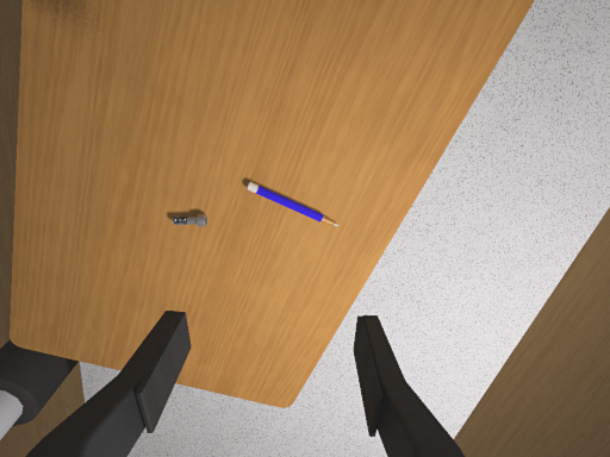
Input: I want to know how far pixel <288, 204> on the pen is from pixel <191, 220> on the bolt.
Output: Approximately 0.095 m
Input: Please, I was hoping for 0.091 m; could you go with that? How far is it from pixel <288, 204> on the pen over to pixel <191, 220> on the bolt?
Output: Approximately 0.095 m
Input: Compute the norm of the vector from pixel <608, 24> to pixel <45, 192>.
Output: Approximately 0.507 m
